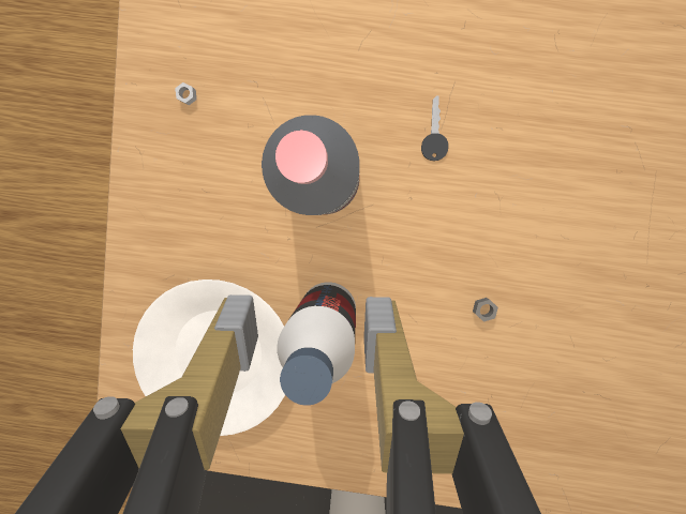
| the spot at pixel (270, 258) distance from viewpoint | 381 millimeters |
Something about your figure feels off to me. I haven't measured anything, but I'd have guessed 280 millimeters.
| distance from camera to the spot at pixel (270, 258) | 381 millimeters |
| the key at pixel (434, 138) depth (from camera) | 359 millimeters |
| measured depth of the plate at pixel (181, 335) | 390 millimeters |
